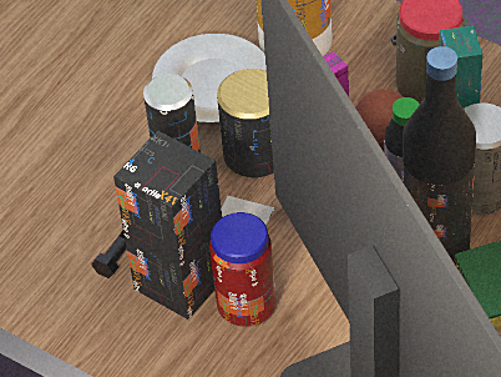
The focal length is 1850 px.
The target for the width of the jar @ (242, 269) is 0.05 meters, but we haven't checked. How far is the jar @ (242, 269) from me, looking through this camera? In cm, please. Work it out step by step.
True size: about 6.1 cm
Edge pixels: (213, 271), (272, 266)
Apparent size = sqrt((272 - 213)^2 + (271 - 266)^2) = 59 px
Depth = focal length * true size / apparent size = 1850 * 6.1 / 59 = 191.3 cm
